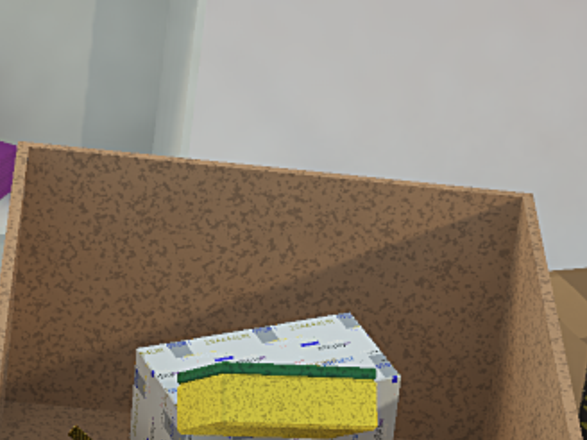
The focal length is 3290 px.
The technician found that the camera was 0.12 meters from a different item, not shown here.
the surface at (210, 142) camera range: 3.99 meters
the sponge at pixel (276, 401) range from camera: 1.66 meters
